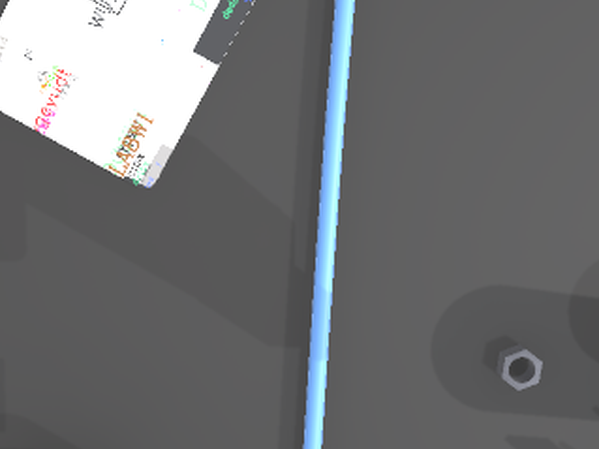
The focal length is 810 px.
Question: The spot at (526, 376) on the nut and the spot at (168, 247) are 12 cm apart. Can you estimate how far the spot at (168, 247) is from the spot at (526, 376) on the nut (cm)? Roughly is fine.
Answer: 12 cm

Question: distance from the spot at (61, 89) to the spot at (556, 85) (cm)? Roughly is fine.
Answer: 15 cm

